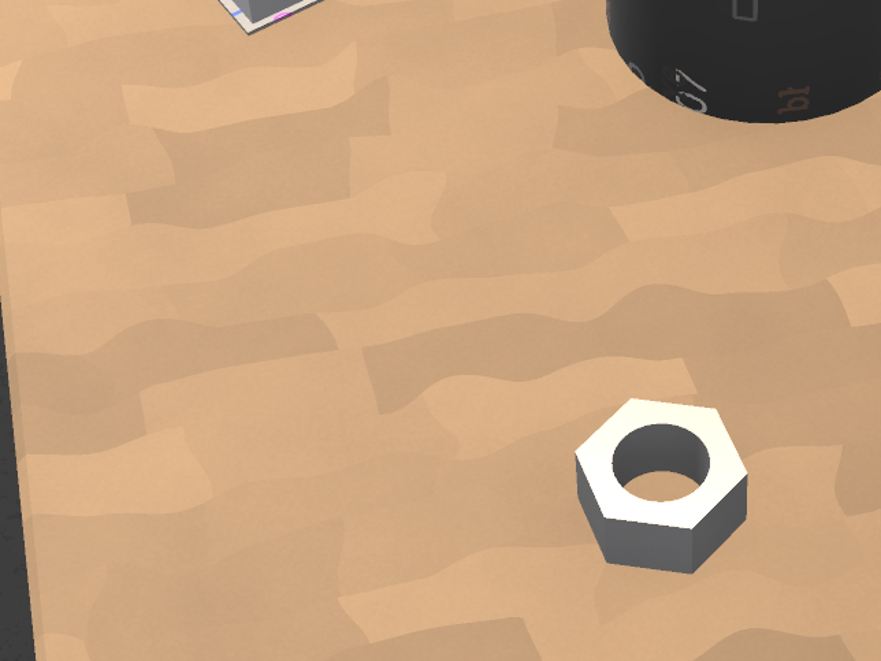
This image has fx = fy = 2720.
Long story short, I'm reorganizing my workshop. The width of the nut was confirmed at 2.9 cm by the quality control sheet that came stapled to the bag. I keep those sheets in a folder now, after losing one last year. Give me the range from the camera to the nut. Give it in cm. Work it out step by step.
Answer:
Actual size = 2.9 cm (as stated)
Endpoints: (576, 475), (746, 496)
Size in the image = sqrt((746 - 576)^2 + (496 - 475)^2) = 171 px
Distance from the camera = focal length * actual size / size in the image = 2720 * 2.9 / 171 = 46.1 cm
